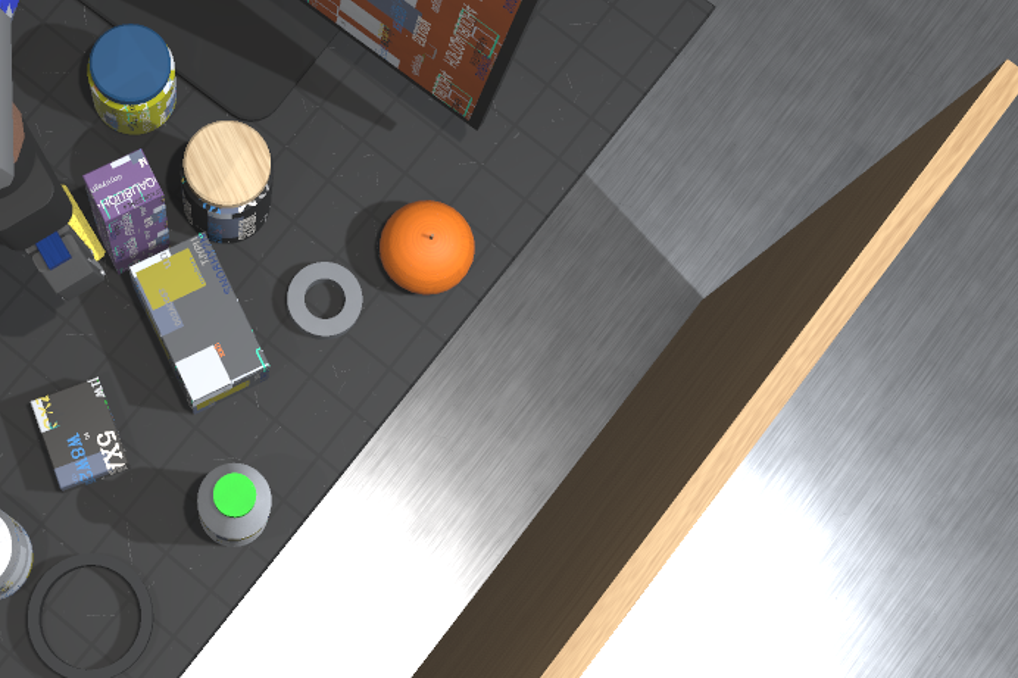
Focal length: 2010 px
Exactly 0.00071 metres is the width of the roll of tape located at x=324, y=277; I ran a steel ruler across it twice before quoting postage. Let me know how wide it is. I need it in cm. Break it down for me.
0.00071 metres can't be right, so I'll go by the picture.
Depth: about 155.4 cm
Edge pixels: (287, 300), (361, 300)
Size in the image = 361 - 287 = 74 px
True size = depth * size in the image / focal length = 155.4 * 74 / 2010 = 5.7 cm
